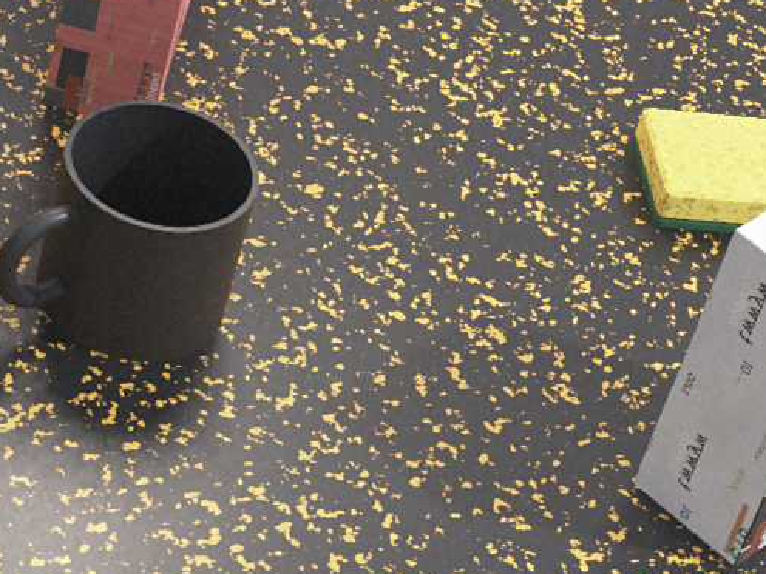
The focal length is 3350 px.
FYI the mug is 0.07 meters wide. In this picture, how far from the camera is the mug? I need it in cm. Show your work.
Real span = 7.0 cm (your figure)
Opposite edges: (57, 180), (231, 279)
Span in the image = √((231 - 57)² + (279 - 180)²) = 200 px
Depth = focal length × real span / span in the image = 3350 × 7.0 / 200 = 117.2 cm
